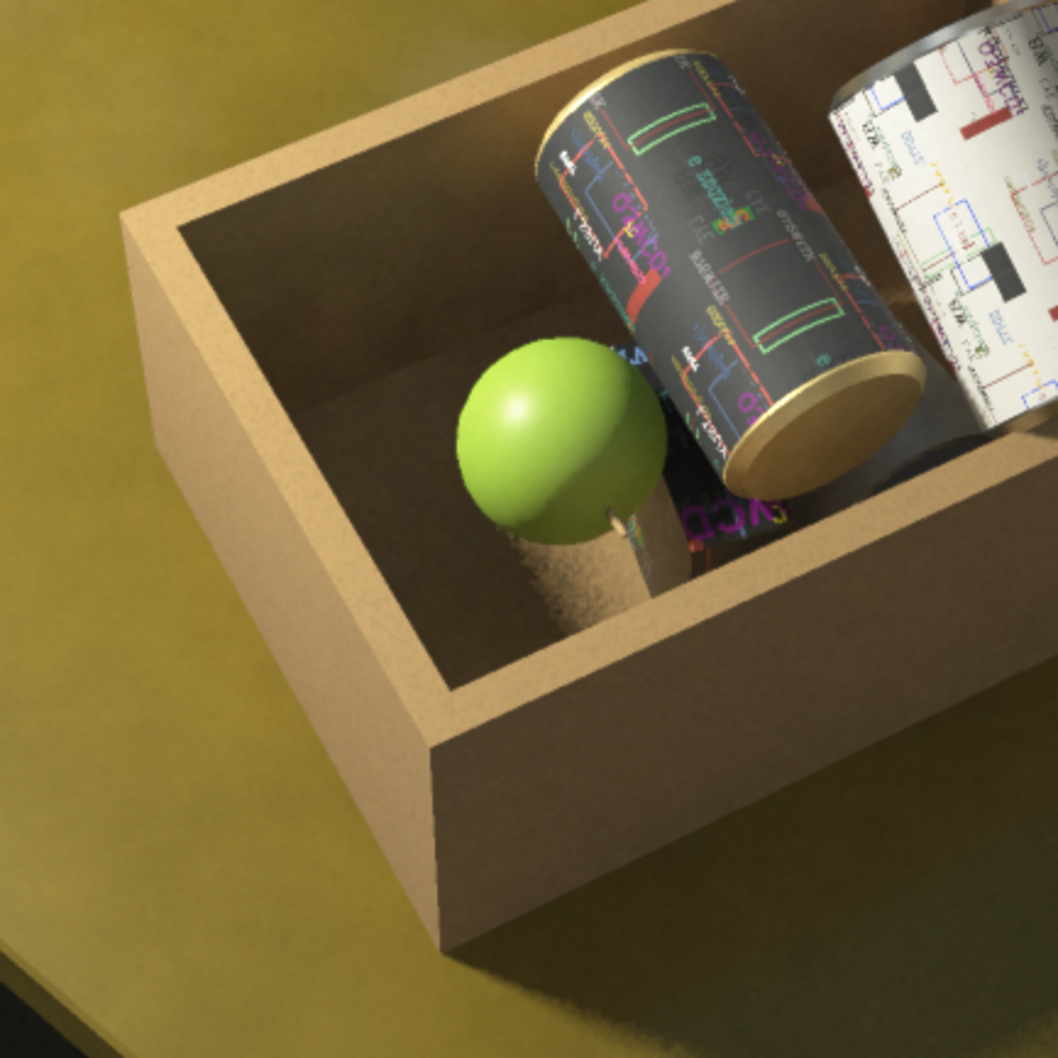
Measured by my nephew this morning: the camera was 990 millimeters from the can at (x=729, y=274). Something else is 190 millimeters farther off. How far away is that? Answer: 1180 millimeters.
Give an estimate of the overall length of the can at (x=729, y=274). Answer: Approx. 133 millimeters.
